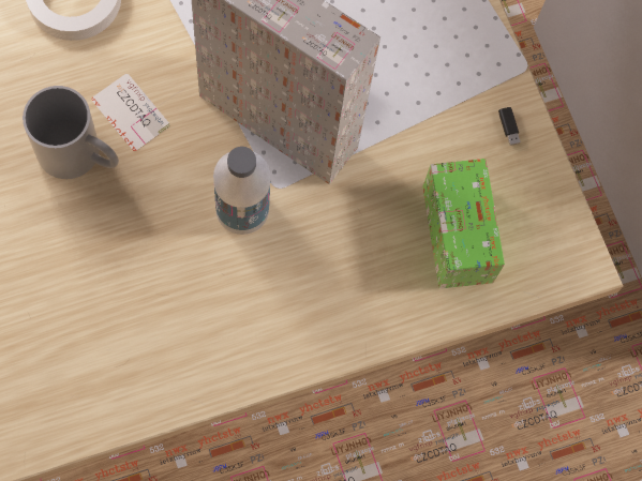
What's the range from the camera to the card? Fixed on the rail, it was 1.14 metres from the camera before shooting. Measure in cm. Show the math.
Distance from the camera ~ 114.0 cm (from the question)
So the depth is 114.0 cm.
